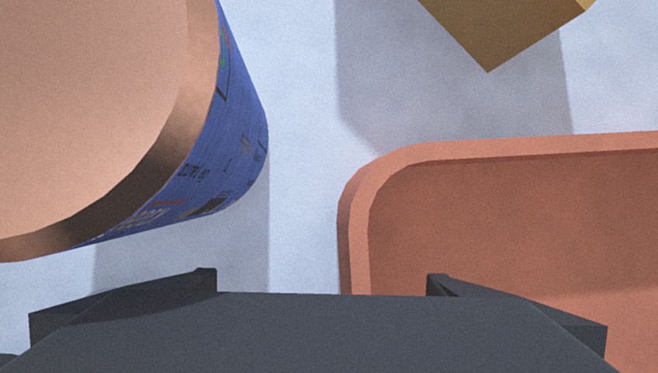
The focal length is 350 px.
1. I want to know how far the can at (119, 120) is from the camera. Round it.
5 centimeters
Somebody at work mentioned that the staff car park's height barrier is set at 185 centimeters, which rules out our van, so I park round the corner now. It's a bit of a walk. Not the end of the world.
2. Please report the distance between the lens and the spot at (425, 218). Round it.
17 centimeters
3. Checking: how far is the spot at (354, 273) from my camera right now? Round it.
13 centimeters
